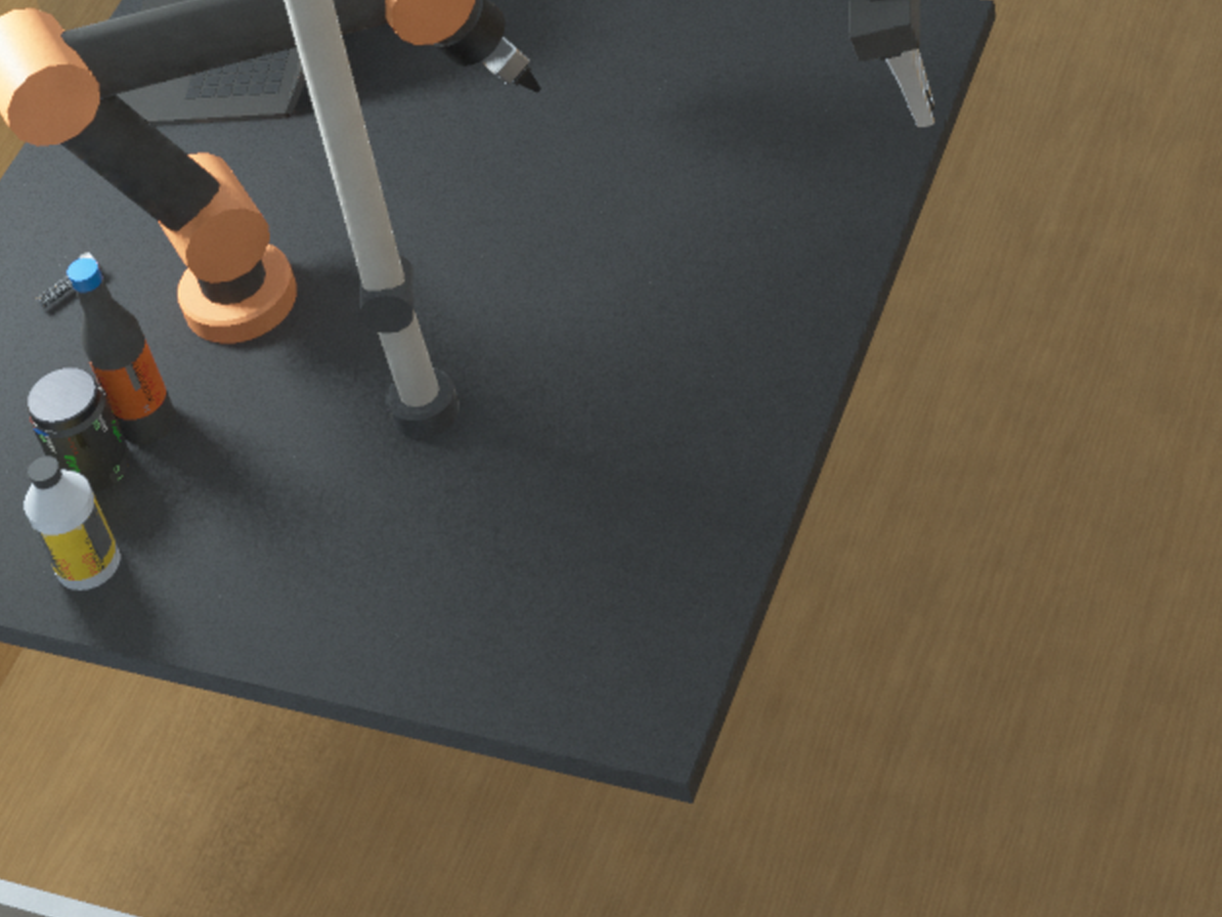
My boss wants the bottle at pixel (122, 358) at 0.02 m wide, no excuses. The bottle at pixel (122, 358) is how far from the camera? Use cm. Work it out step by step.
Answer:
Physical span ~ 5.6 cm
Edge pixels: (91, 361), (143, 339)
Span in pixels = sqrt((143 - 91)**2 + (361 - 339)**2) = 56 px
Focal length ~ 2870 px
Depth = focal length * physical span / span in pixels = 2870 * 5.6 / 56 = 287.0 cm
